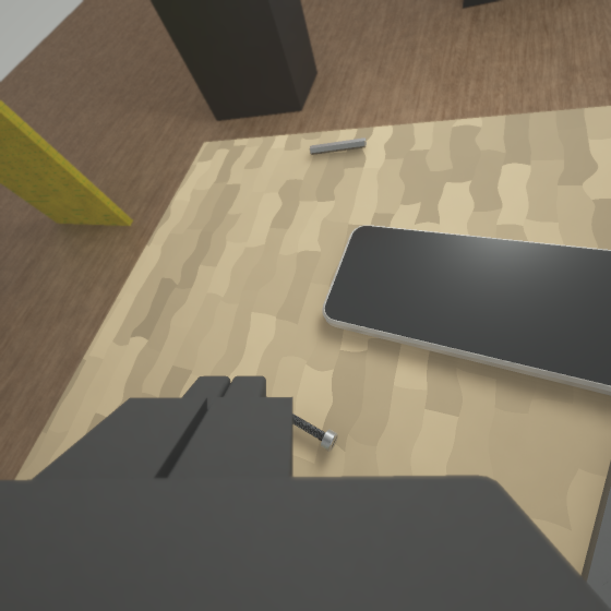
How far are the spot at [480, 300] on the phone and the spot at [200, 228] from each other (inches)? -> 8.5 inches
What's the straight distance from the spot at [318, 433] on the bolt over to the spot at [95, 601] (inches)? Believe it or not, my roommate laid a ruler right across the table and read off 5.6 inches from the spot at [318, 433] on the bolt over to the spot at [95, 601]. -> 5.6 inches
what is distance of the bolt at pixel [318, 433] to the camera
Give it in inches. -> 6.6 inches
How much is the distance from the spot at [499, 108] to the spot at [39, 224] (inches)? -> 94.2 inches
